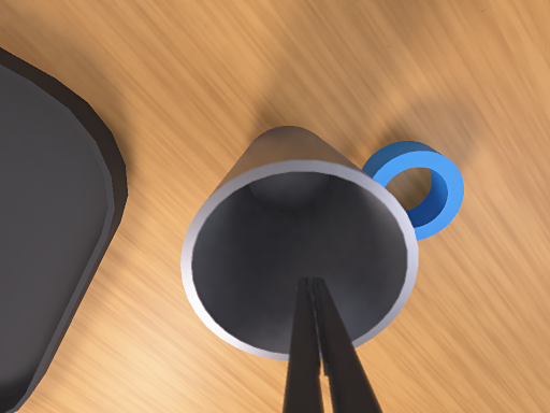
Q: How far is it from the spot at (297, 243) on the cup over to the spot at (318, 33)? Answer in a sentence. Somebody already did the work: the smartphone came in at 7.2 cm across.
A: Going straight from the spot at (297, 243) on the cup to the spot at (318, 33) covers 9.5 cm.
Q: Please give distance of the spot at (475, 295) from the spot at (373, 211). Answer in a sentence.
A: The Euclidean distance from the spot at (475, 295) to the spot at (373, 211) measures 14.1 cm.
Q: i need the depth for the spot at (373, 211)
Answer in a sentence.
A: The depth of the spot at (373, 211) is 12.7 cm.
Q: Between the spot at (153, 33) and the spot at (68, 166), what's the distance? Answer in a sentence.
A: The spot at (153, 33) and the spot at (68, 166) are 7.9 cm apart.
